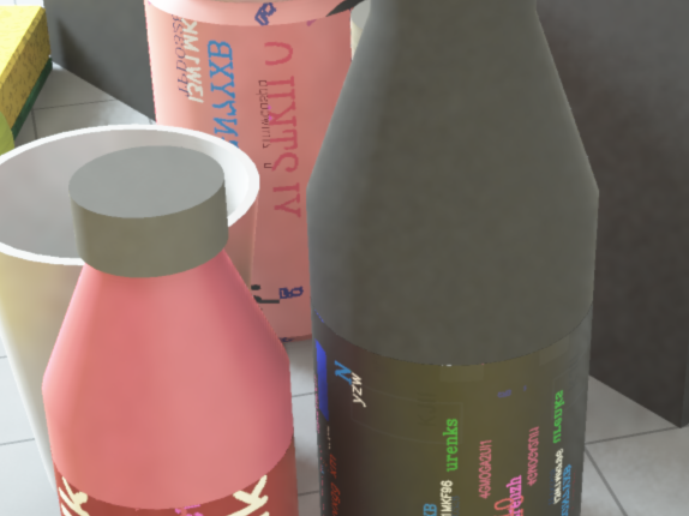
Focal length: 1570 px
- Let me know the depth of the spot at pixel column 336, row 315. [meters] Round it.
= 0.32
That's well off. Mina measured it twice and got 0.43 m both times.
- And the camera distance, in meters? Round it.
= 0.43
